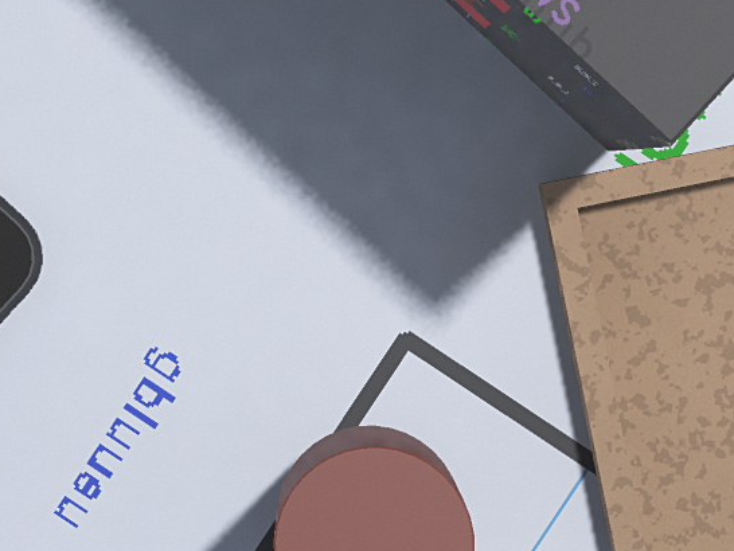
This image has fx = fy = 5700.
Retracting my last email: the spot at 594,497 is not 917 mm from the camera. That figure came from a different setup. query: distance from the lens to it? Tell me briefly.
Depth: 1182 mm.
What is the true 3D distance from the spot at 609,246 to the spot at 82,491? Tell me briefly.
It's about 120 mm.
